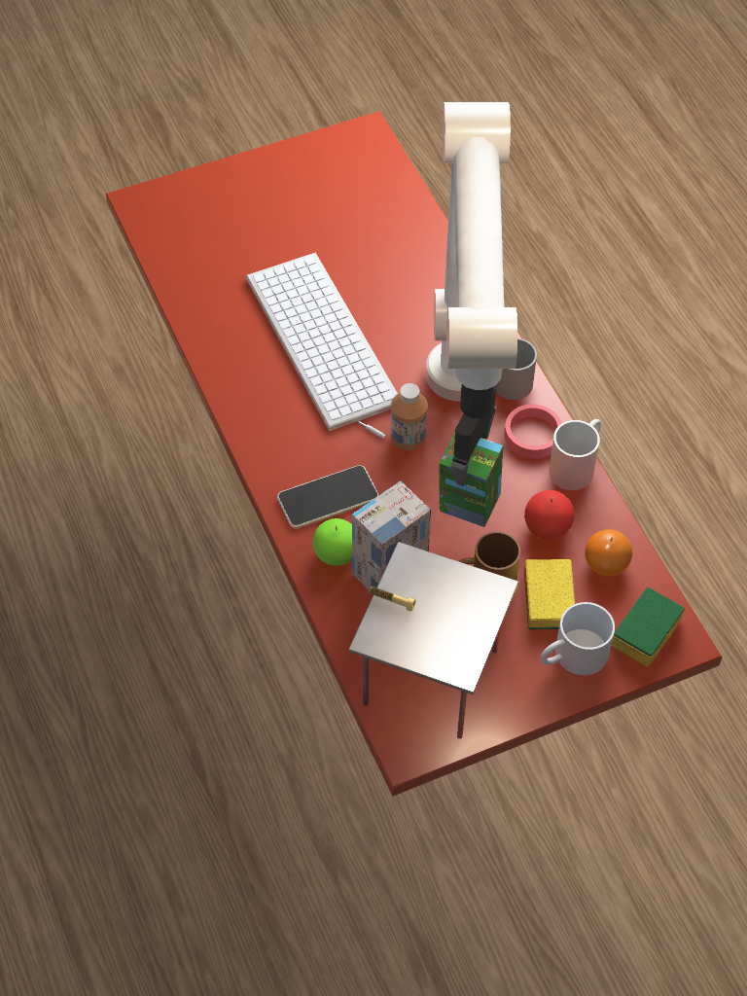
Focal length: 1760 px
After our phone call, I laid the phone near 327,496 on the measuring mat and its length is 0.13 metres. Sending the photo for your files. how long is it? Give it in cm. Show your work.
Actual span ≈ 13.0 cm (given)
Answer: 13.0 cm
